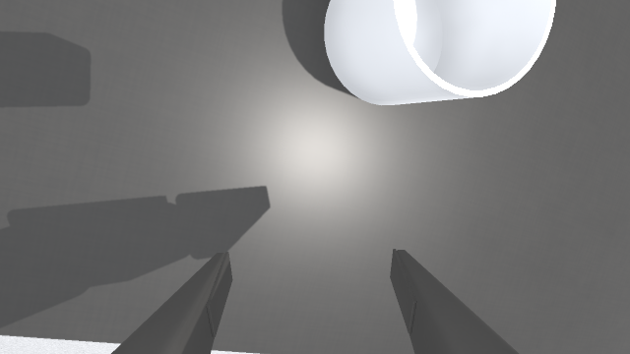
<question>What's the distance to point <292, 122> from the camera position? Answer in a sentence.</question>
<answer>Point <292, 122> is at a depth of 8.4 in.</answer>
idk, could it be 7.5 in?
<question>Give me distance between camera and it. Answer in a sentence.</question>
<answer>Relative to the camera, point <292, 122> sits at a depth of 8.4 in.</answer>
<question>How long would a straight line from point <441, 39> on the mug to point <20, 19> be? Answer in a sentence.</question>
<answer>A string stretched from point <441, 39> on the mug to point <20, 19> would measure 9.8 in.</answer>
